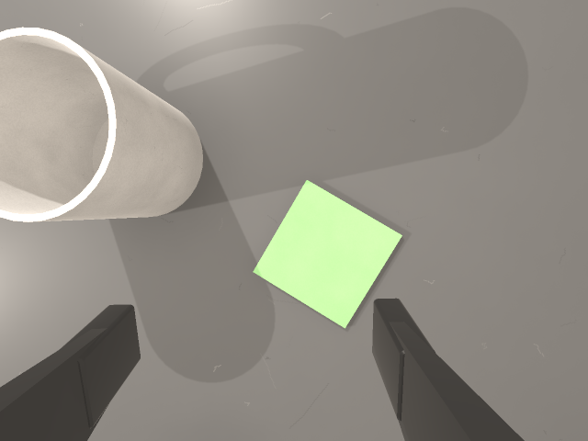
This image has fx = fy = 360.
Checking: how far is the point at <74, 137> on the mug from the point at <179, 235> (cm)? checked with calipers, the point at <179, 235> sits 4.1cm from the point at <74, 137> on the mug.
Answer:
4.1 cm
